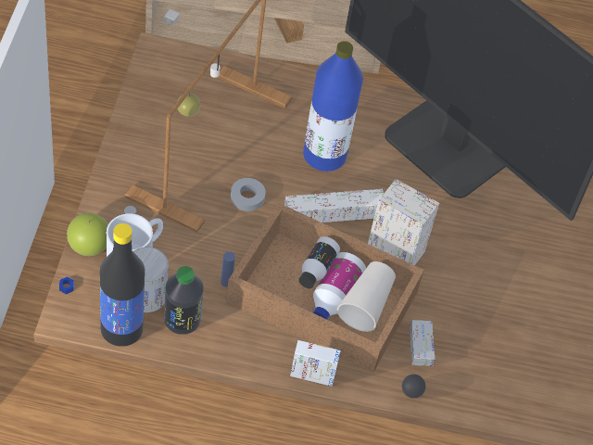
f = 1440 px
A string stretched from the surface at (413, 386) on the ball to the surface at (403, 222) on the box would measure 0.3 m.
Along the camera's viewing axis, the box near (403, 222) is 2.62 m out.
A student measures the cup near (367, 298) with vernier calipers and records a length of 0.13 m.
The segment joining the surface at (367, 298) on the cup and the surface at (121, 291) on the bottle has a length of 0.45 m.
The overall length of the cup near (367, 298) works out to 0.13 m.
